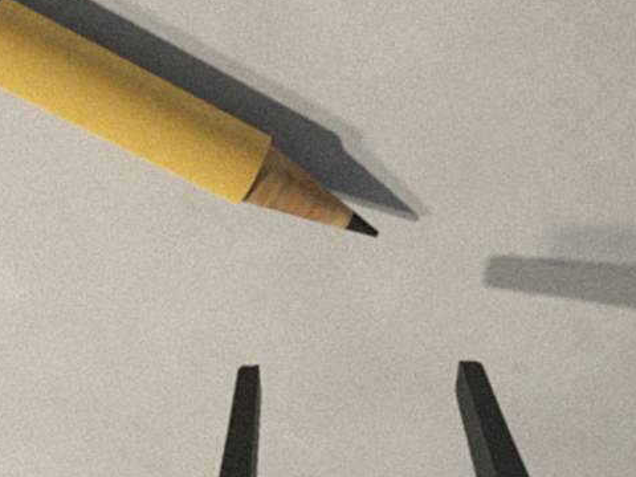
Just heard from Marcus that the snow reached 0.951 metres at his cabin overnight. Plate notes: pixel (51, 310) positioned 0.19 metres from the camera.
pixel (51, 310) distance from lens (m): 0.19
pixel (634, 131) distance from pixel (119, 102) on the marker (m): 0.113
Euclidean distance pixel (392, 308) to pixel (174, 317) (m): 0.061
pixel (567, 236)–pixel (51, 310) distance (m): 0.141
